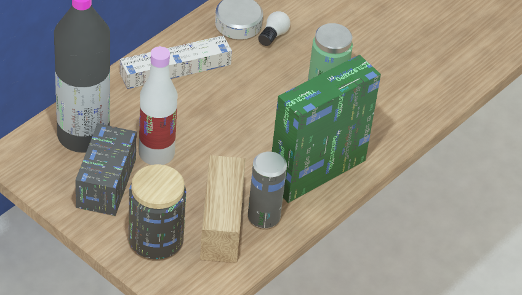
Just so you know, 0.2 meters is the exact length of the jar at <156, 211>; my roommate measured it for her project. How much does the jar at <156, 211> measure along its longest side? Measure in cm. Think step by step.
Physical size ≈ 20.0 cm (given)
So the length is 20.0 cm.
